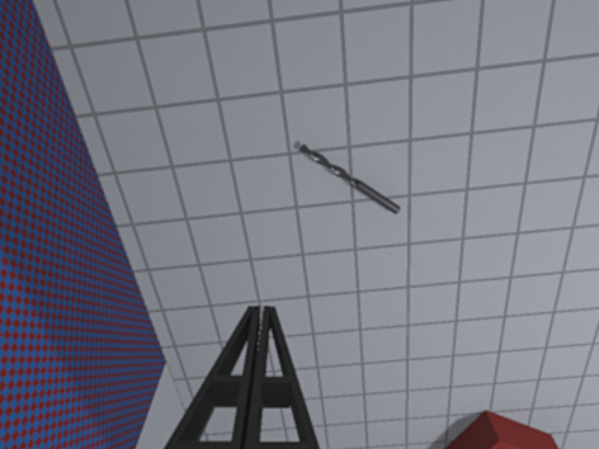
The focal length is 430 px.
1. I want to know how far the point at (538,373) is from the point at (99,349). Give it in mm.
801
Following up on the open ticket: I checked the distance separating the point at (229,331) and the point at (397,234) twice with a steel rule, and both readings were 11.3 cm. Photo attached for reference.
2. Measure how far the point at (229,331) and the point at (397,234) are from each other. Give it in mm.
113
